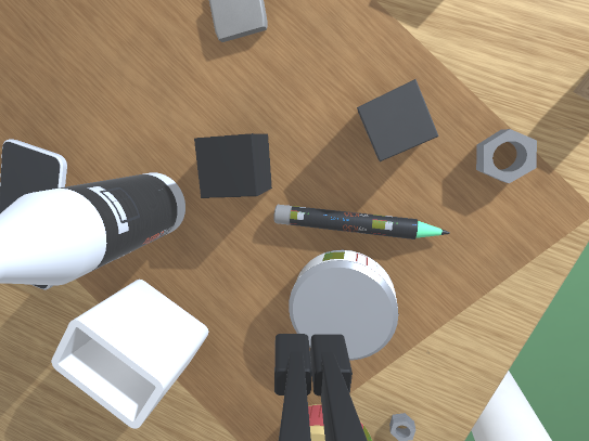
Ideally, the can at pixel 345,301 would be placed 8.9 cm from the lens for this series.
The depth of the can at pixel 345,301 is 27.7 cm.
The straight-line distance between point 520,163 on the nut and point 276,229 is 18.8 cm.
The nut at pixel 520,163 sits 25.6 cm from the camera.
